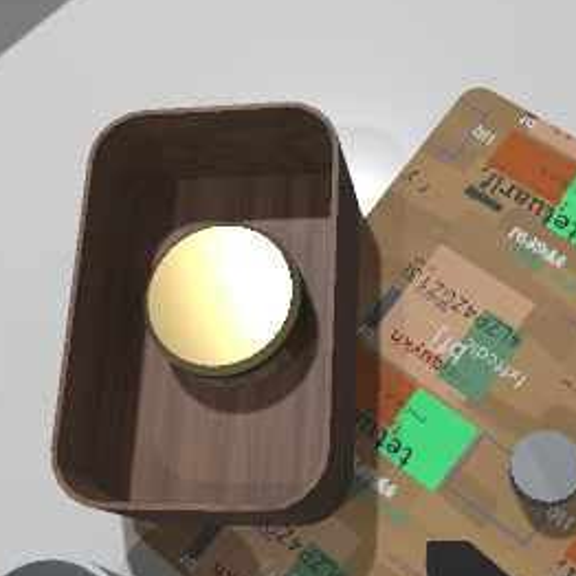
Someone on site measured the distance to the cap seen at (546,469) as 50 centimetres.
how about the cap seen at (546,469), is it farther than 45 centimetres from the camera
yes
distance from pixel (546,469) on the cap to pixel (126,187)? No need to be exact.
33 centimetres
